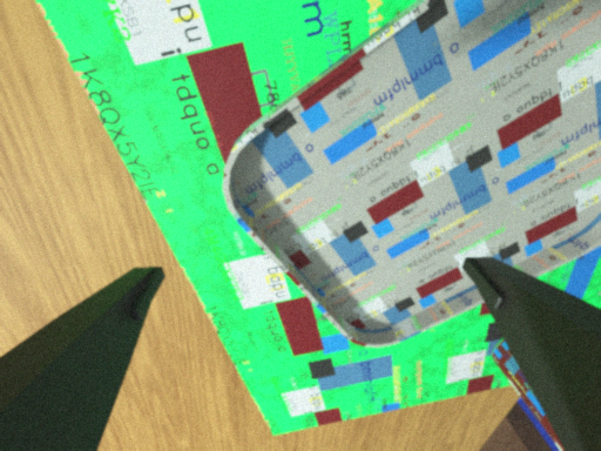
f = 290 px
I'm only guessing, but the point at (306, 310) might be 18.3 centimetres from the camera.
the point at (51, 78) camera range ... 16.9 centimetres
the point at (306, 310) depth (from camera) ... 28.5 centimetres
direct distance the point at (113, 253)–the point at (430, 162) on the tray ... 25.9 centimetres
